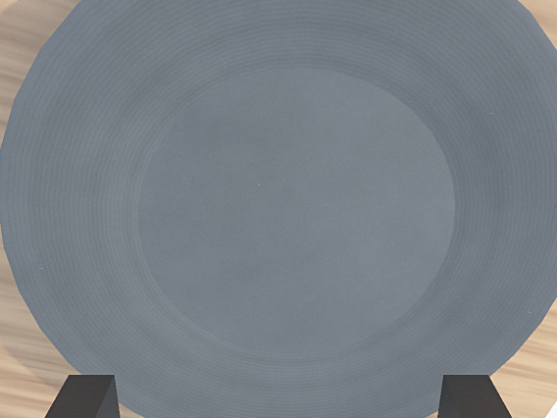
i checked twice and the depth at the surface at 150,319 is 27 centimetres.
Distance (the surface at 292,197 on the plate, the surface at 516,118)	10.4 centimetres
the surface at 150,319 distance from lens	27 centimetres
